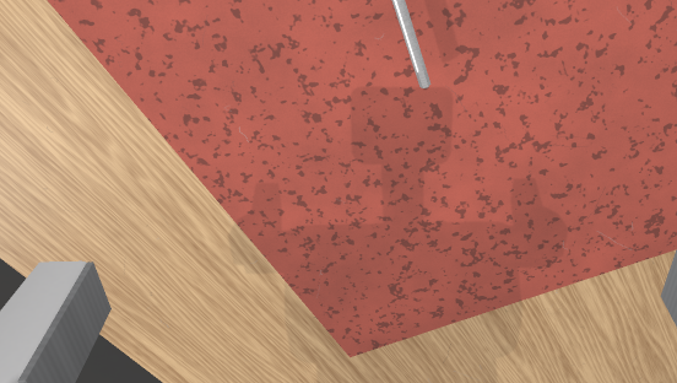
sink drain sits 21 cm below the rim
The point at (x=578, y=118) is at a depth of 32 cm.
